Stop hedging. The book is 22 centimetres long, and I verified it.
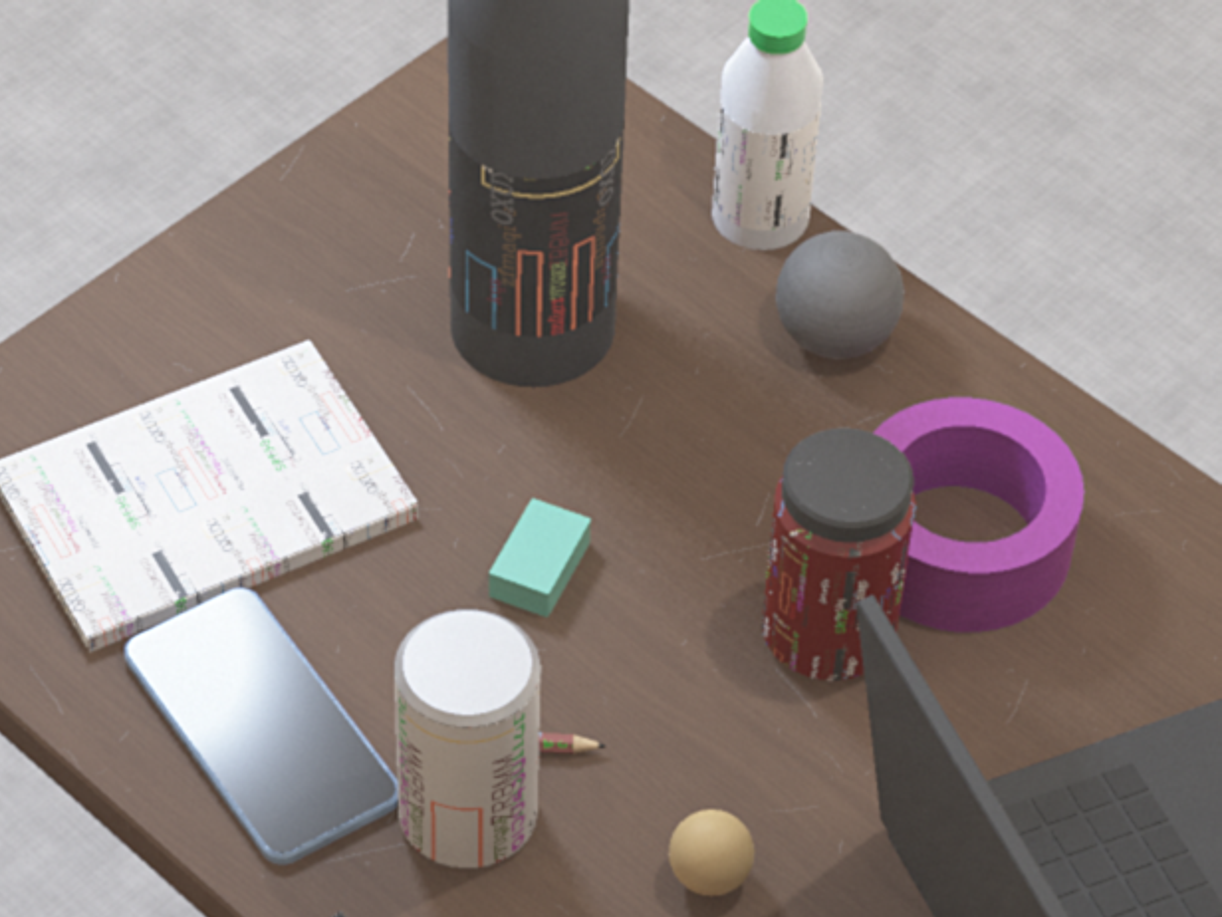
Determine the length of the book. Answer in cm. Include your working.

Actual size ≈ 22.0 cm (from the question)
Answer: 22.0 cm
